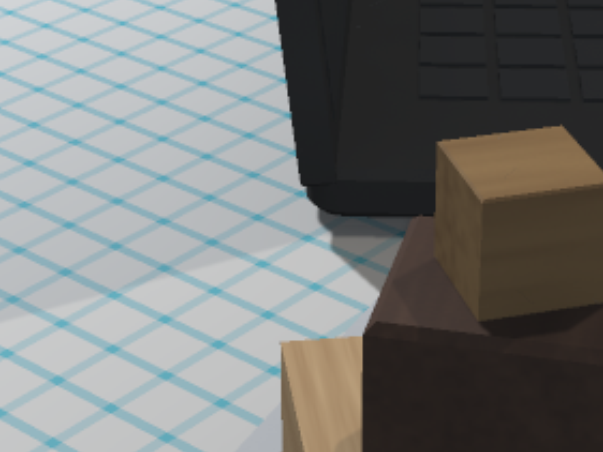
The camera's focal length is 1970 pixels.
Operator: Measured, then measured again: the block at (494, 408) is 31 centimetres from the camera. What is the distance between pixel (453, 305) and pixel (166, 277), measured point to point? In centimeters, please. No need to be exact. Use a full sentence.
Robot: A string stretched from pixel (453, 305) to pixel (166, 277) would measure 23 centimetres.
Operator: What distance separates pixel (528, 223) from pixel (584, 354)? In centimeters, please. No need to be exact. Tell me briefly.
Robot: Straight-line distance, pixel (528, 223) to pixel (584, 354): 2 centimetres.
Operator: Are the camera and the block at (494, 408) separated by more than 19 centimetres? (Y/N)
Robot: Y
